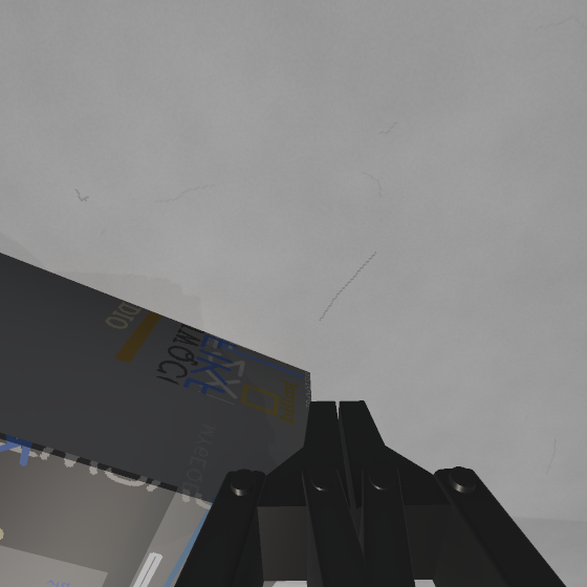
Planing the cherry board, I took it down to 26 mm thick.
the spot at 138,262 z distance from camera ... 129 mm
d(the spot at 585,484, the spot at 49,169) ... 261 mm
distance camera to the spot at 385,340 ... 142 mm
